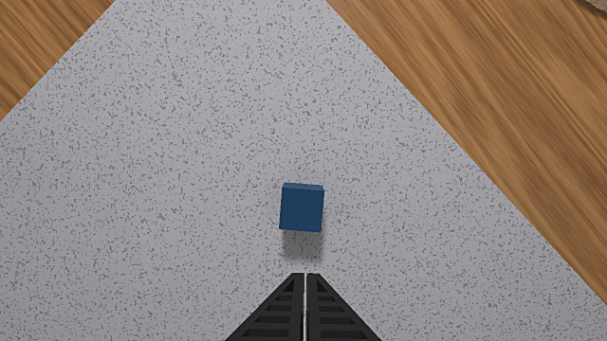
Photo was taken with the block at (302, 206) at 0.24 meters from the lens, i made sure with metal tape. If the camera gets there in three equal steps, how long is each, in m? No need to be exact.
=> That comes to 0.08 meters.
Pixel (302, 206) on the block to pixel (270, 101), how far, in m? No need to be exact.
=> Straight line: 0.09 meters.
